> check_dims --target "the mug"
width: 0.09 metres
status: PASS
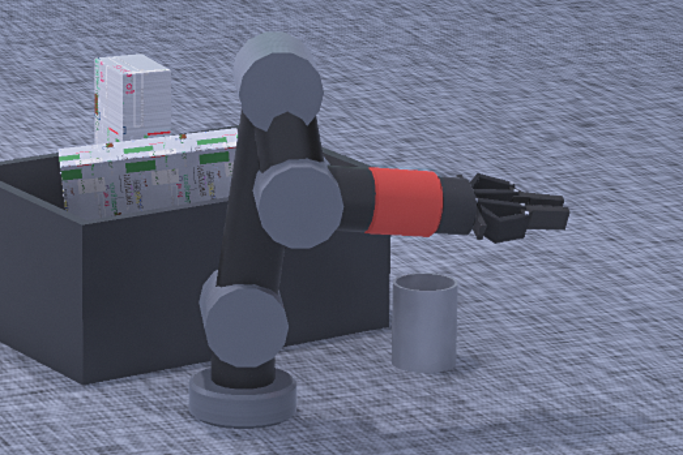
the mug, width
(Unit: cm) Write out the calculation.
Real size ≈ 9.0 cm (your figure)
There's nothing to calculate: the width is 9.0 cm.
